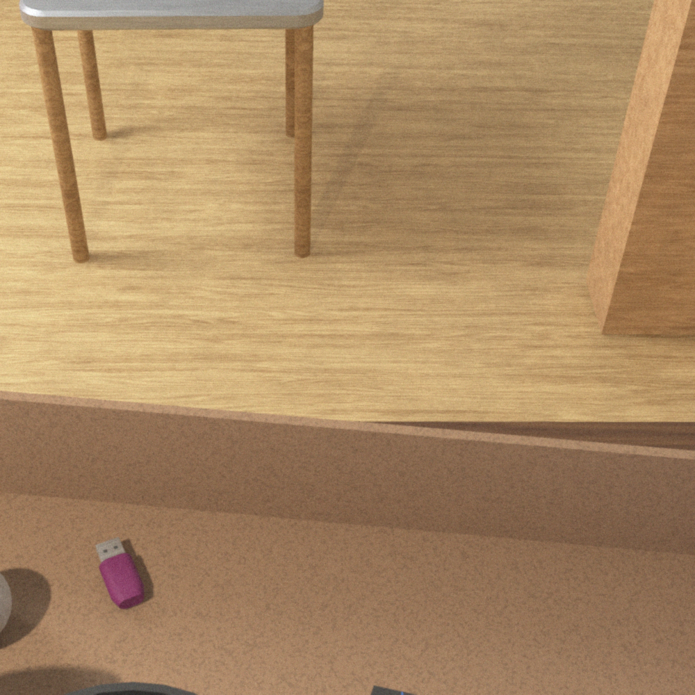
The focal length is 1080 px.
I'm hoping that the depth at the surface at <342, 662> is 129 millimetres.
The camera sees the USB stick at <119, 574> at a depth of 515 millimetres.
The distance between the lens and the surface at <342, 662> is 496 millimetres.
